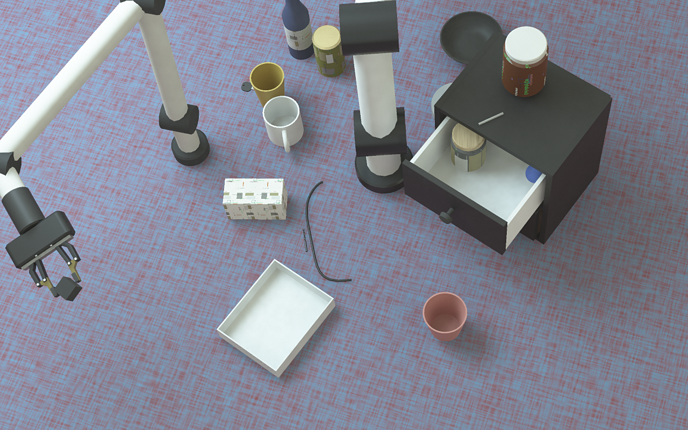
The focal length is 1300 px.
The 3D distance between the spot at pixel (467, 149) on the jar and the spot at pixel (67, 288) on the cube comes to 0.8 m.
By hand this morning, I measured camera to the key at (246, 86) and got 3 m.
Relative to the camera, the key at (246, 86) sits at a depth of 3 m.
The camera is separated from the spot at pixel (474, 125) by 2.6 m.
